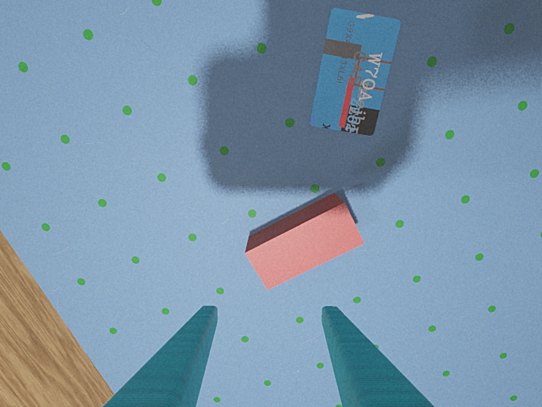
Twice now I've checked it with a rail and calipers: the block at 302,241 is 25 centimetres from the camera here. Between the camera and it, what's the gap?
25 centimetres.
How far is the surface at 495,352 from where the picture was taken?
33 centimetres.
